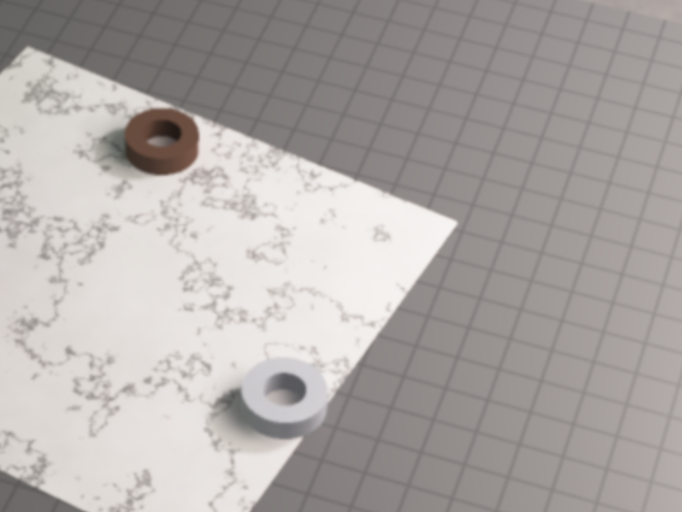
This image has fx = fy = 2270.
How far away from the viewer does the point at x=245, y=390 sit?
1.64 meters

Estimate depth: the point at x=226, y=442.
1.63 meters

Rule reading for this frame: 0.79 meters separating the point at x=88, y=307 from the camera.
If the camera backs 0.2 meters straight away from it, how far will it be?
0.99 meters

